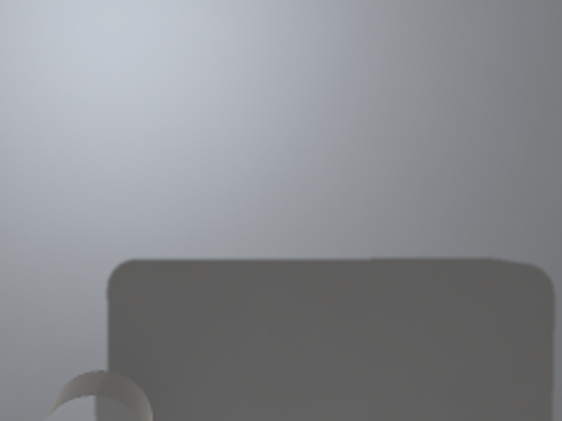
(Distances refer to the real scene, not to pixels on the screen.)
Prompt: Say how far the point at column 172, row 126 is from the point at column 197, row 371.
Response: 59 millimetres

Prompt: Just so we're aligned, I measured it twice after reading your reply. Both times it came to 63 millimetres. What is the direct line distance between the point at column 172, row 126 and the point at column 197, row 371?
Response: 63 millimetres

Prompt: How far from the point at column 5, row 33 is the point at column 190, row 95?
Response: 48 millimetres

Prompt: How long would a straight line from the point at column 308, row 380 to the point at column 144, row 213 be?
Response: 60 millimetres

